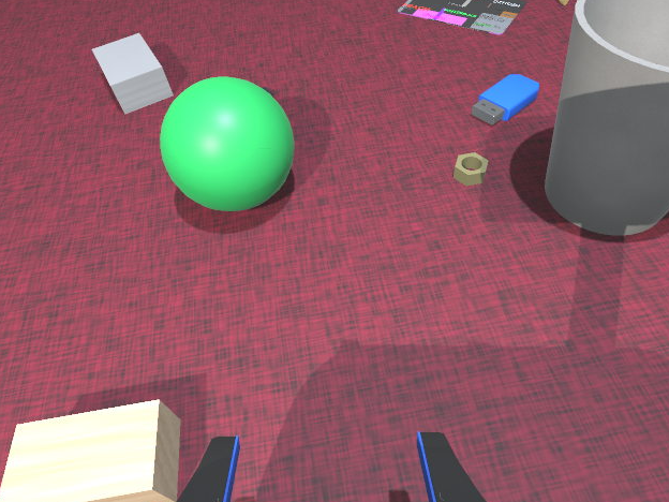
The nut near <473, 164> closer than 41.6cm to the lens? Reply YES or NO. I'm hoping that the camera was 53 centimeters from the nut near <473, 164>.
YES
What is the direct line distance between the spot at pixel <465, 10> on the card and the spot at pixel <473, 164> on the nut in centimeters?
17.7cm
